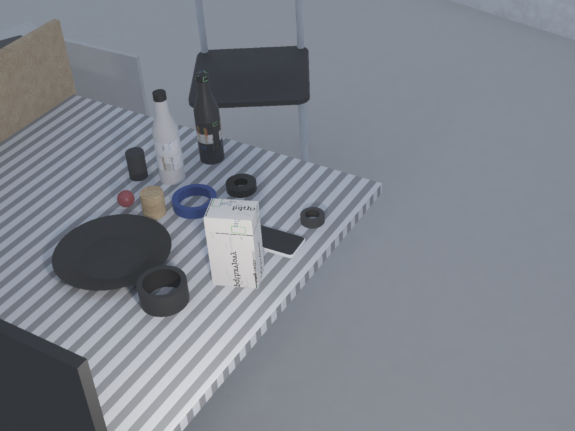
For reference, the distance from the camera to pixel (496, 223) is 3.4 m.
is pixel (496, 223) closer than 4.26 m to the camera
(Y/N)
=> Y
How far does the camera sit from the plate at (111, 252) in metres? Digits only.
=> 1.96
